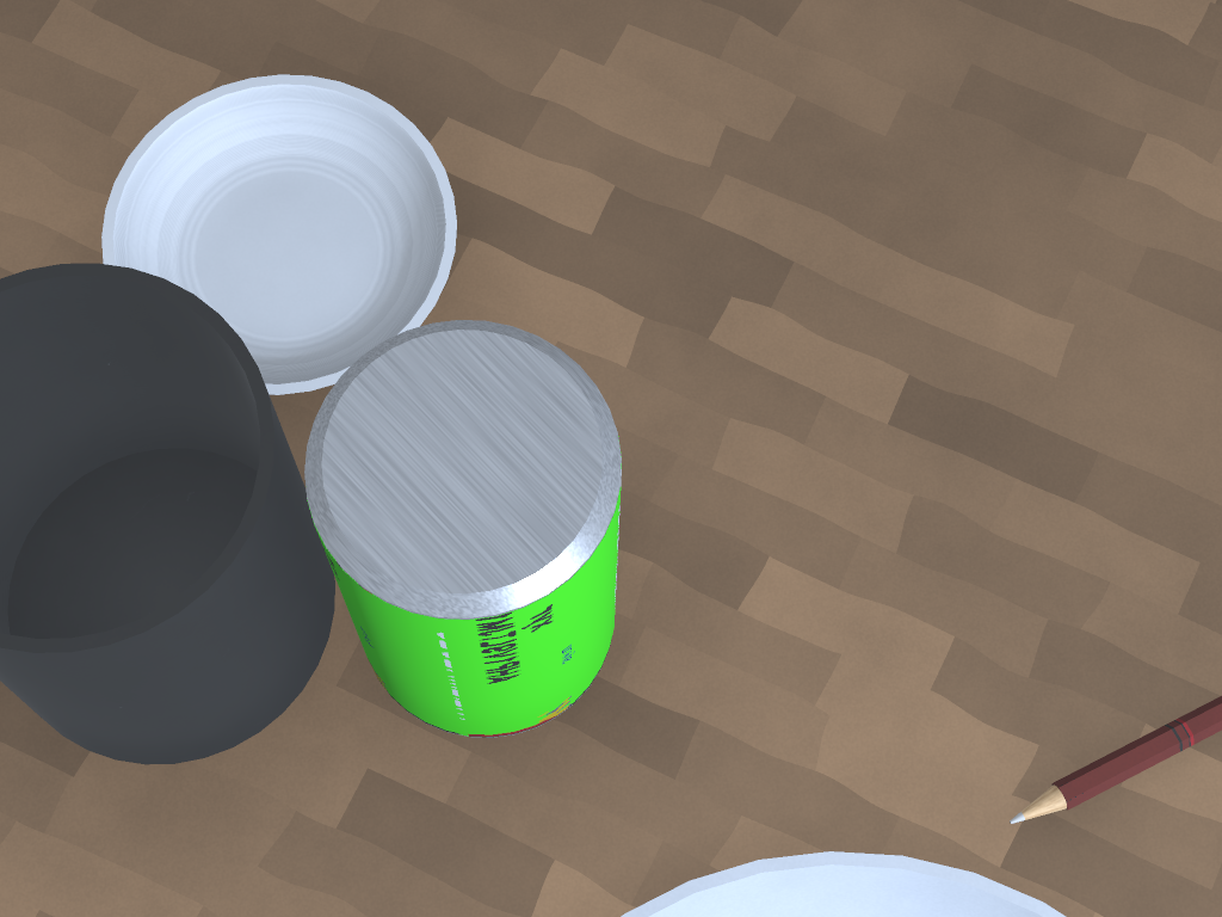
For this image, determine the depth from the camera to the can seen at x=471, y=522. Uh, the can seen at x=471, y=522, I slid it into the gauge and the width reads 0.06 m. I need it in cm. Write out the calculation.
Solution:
Real size = 6.0 cm, as given
Edges: (315, 528), (618, 528)
Size in pixels = 618 - 315 = 303 px
Focal length ≈ 2080 px
Distance from the camera = focal length × real size / size in pixels = 2080 × 6.0 / 303 = 41.2 cm
